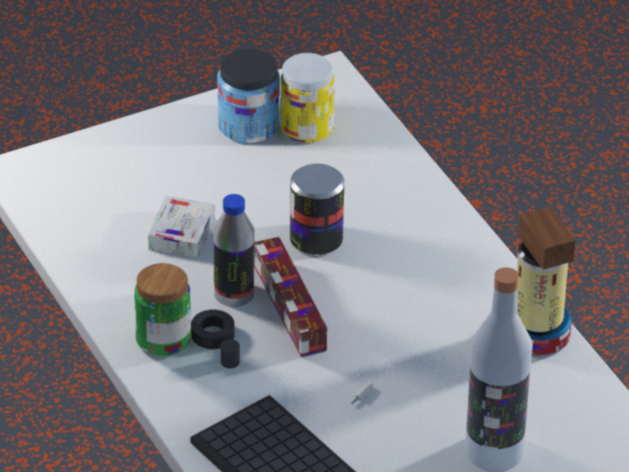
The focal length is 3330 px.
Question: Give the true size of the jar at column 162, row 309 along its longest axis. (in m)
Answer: 0.12 m

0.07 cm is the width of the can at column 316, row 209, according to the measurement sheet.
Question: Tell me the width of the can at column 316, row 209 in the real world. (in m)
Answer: Roughly 0.07 m. The 0.07 cm figure must have the wrong number or unit.

